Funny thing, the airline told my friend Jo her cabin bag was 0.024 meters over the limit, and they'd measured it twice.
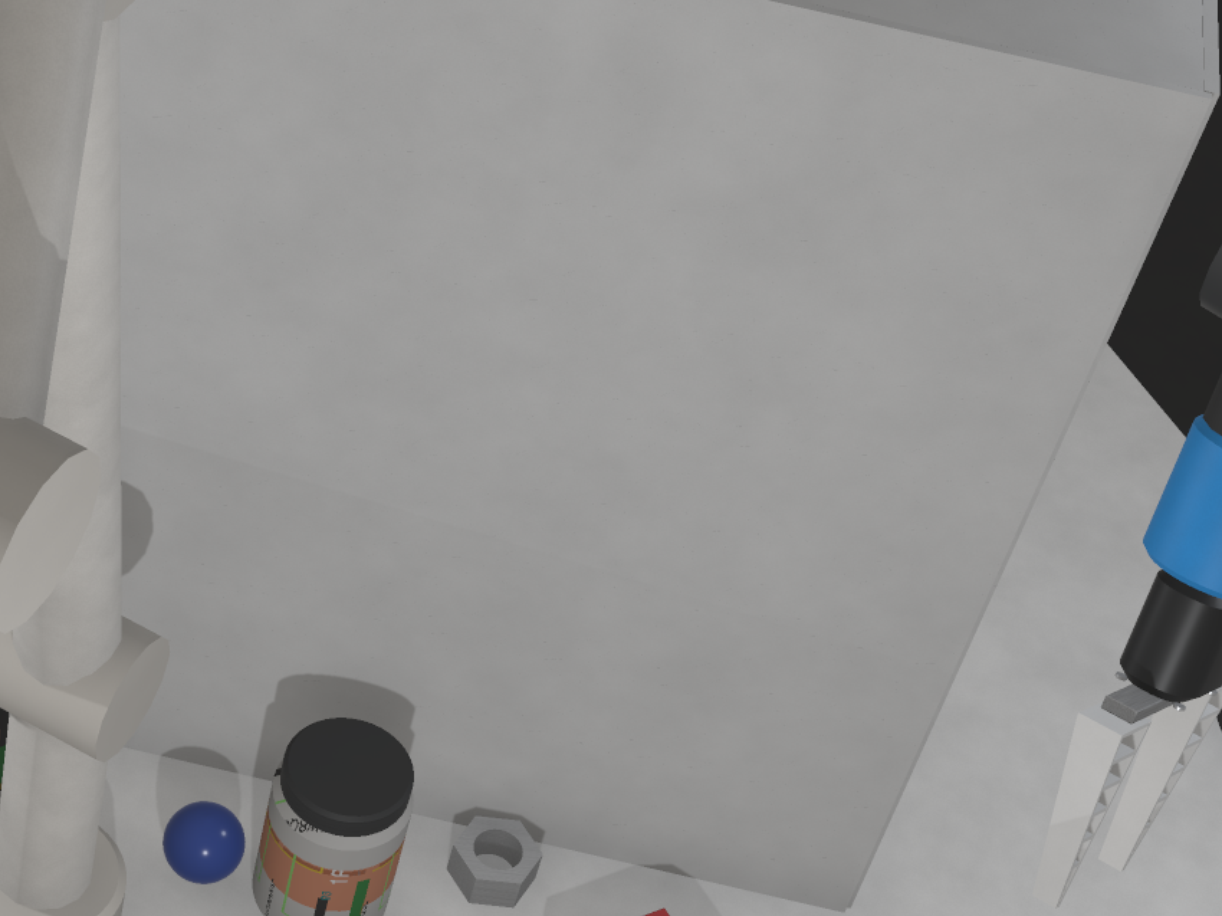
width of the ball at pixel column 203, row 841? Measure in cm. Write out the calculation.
Distance from the camera ≈ 151.6 cm
Edges: (175, 871), (232, 814)
Apparent size = √((232 − 175)² + (871 − 814)²) = 81 px
Focal length ≈ 3180 px
True size = distance from the camera × apparent size / focal length = 151.6 × 81 / 3180 = 3.9 cm
